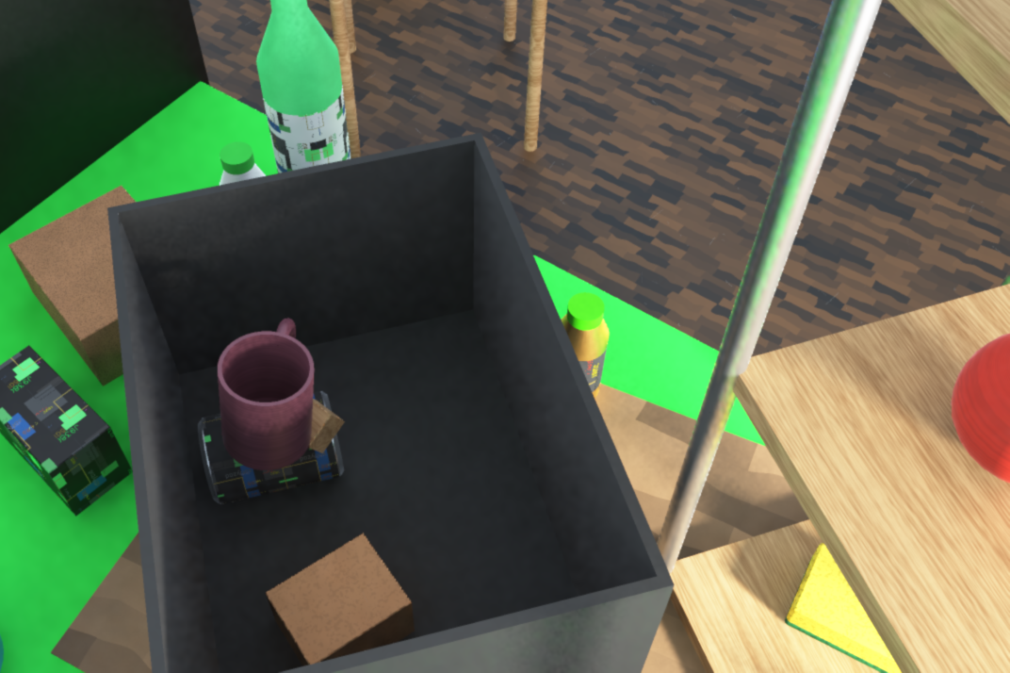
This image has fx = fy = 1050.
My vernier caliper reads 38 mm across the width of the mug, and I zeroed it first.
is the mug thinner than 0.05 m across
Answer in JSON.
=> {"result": true}
